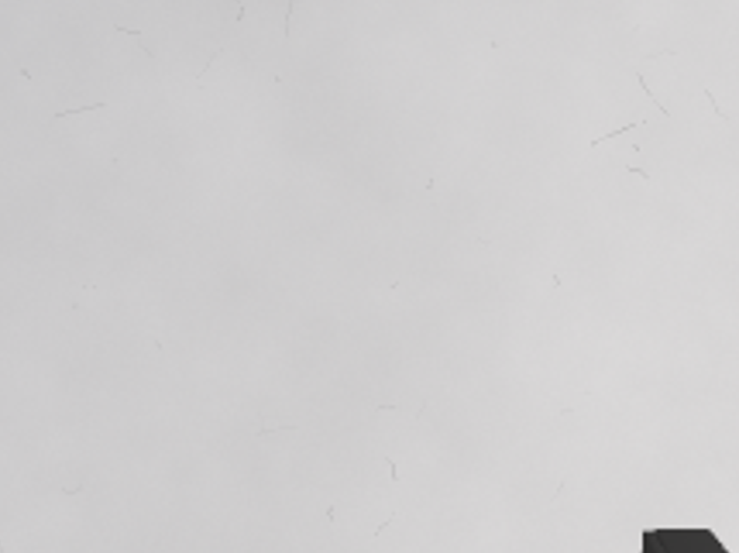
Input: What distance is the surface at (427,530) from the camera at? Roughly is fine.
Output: Roughly 27 cm
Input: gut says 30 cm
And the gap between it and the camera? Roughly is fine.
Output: Roughly 27 cm
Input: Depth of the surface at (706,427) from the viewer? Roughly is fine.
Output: Roughly 28 cm
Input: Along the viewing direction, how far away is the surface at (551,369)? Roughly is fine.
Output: Roughly 28 cm
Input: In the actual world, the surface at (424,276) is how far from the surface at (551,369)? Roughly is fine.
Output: Roughly 3 cm
